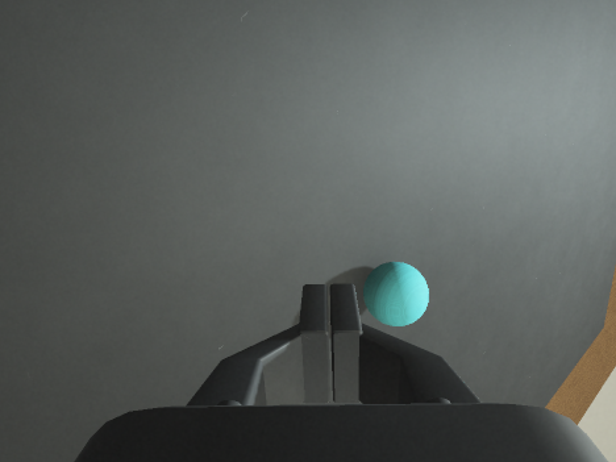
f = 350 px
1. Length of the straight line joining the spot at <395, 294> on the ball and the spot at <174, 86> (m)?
around 0.215 m
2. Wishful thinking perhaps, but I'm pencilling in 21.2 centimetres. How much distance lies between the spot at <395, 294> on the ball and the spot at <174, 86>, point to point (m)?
around 0.215 m
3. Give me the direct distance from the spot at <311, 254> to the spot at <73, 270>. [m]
around 0.158 m
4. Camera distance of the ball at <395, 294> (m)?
around 0.285 m
